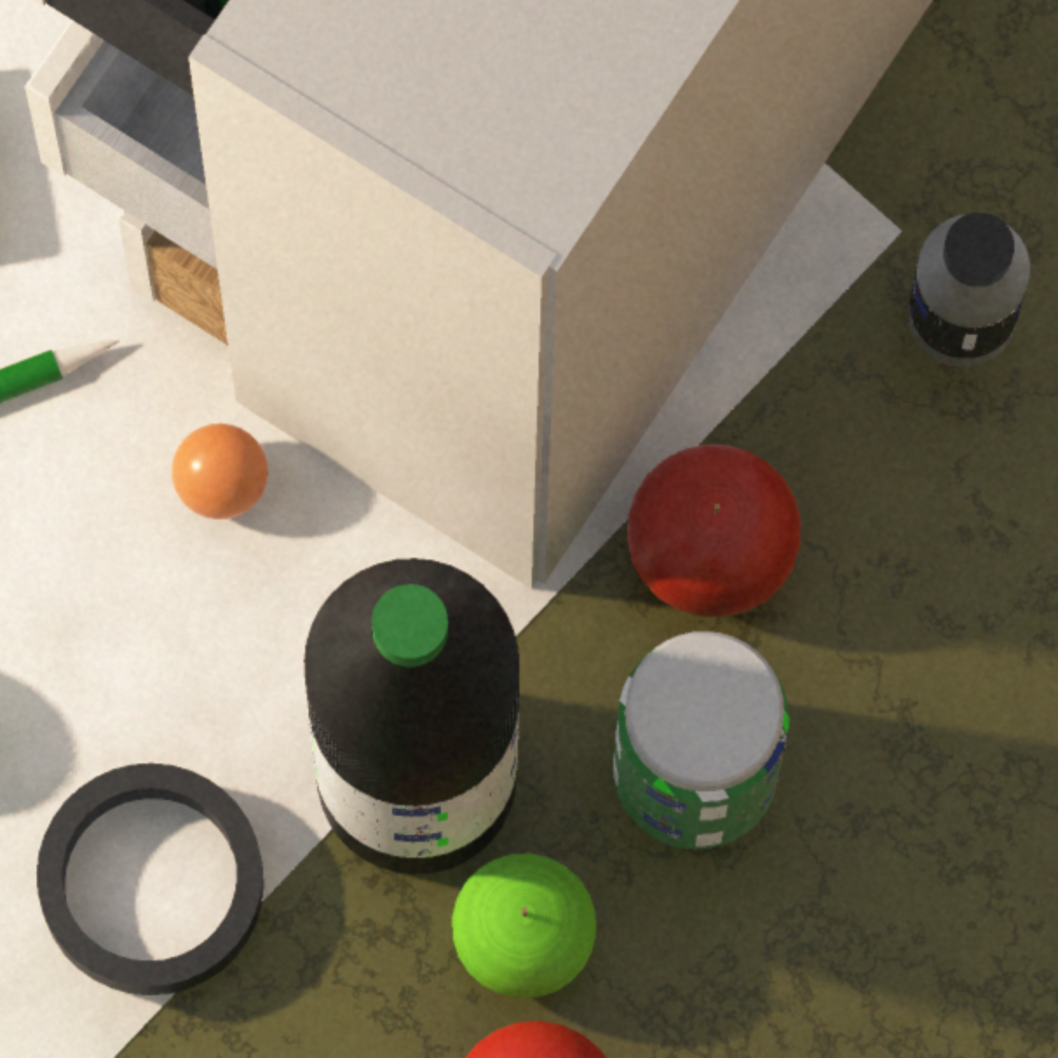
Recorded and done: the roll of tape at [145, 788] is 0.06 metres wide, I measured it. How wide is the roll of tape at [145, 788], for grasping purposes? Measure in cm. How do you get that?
Real size = 6.0 cm, as given
No estimate is needed, so the answer is 6.0 cm.
